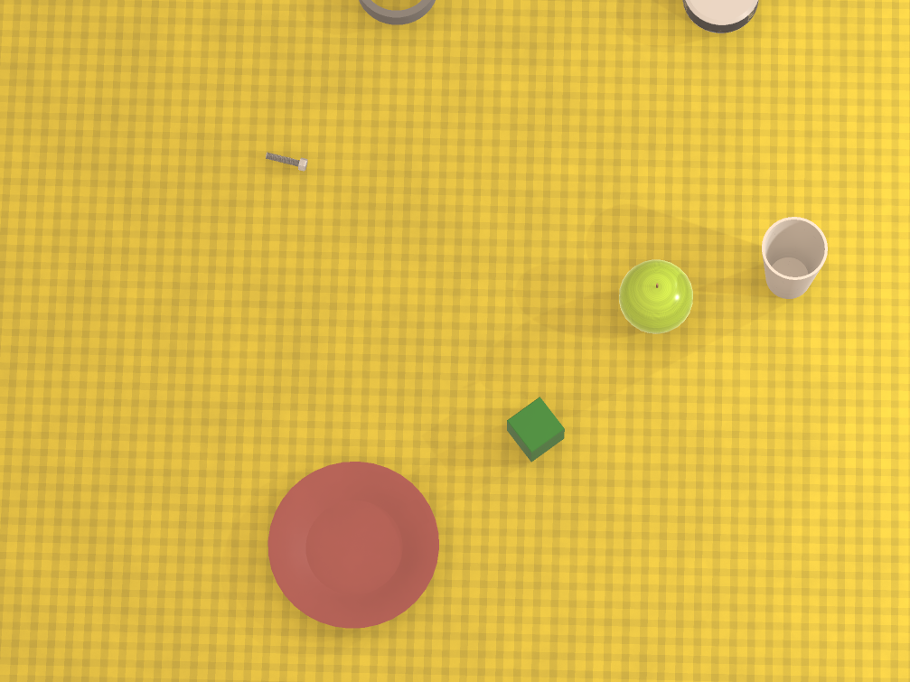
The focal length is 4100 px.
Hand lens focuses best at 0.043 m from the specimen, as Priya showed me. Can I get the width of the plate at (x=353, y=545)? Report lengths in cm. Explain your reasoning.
Depth: about 439.4 cm
Edges: (268, 545), (438, 545)
Size in pixels = 438 - 268 = 170 px
Actual size = depth * size in pixels / focal length = 439.4 * 170 / 4100 = 18.2 cm
